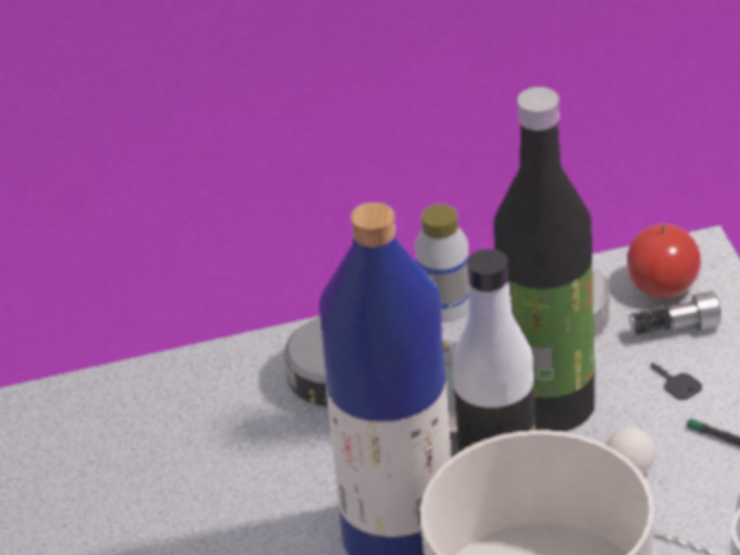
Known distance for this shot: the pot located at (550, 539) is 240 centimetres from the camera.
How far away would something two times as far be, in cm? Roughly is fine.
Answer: 480 centimetres
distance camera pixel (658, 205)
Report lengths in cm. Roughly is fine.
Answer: 392 centimetres
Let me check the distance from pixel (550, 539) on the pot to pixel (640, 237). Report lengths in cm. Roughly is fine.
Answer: 33 centimetres
